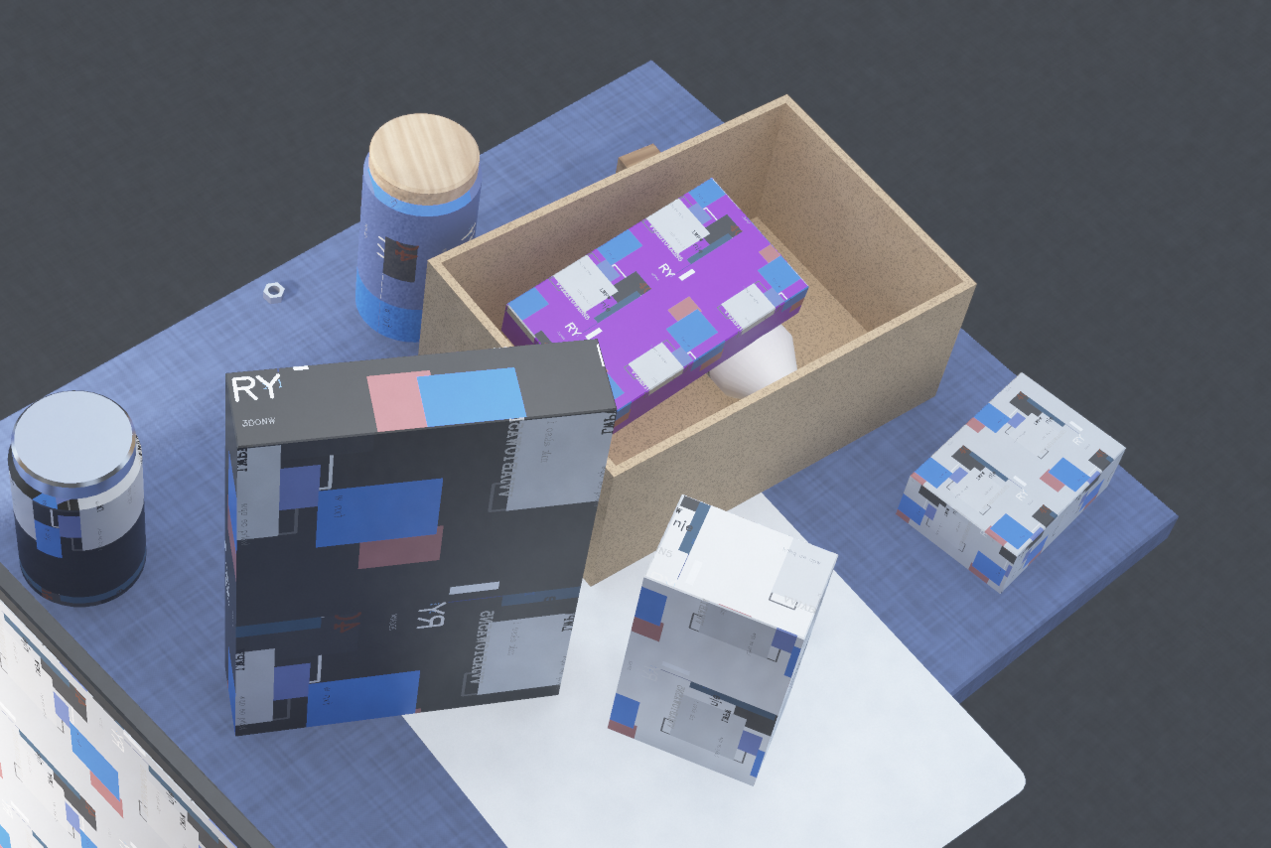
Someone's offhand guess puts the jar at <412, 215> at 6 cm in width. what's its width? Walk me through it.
Depth ≈ 160.0 cm
Opposite edges: (360, 223), (475, 232)
Size in the image = √((475 - 360)² + (232 - 223)²) = 115 px
Focal length ≈ 2450 px
Real size = depth × size in the image / focal length = 160.0 × 115 / 2450 = 7.5 cm
